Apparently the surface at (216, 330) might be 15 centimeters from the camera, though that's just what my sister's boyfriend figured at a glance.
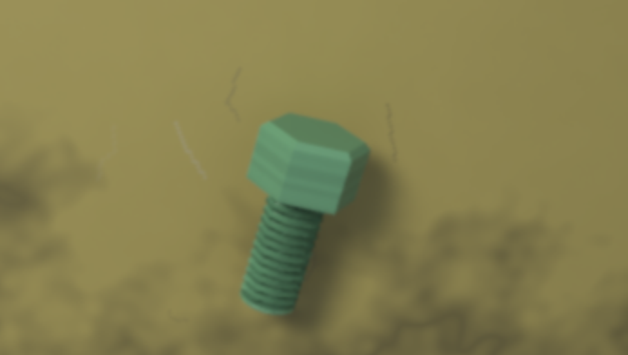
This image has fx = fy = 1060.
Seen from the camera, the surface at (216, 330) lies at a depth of 22 centimeters.
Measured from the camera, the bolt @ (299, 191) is 19 centimeters away.
